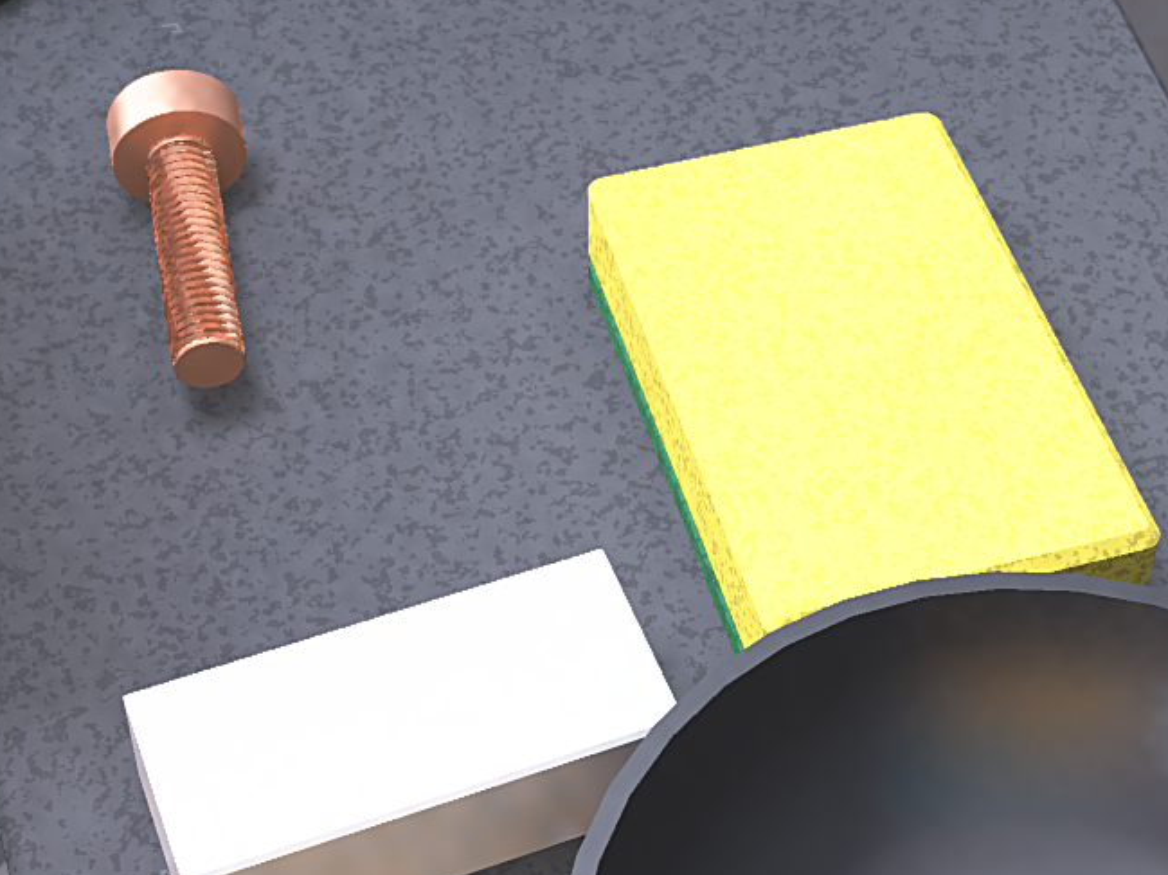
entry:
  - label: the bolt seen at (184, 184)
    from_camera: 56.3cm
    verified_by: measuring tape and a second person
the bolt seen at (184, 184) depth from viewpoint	56.3cm
